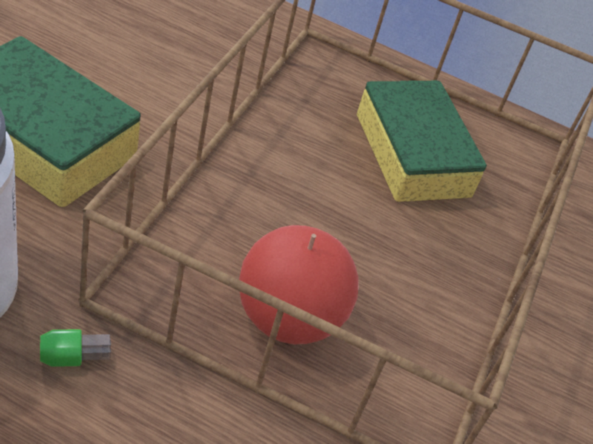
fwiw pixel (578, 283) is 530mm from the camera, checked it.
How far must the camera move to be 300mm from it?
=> That comes to 230mm.
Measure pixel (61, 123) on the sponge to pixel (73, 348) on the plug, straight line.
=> Measured point to point, pixel (61, 123) on the sponge and pixel (73, 348) on the plug are 130mm apart.
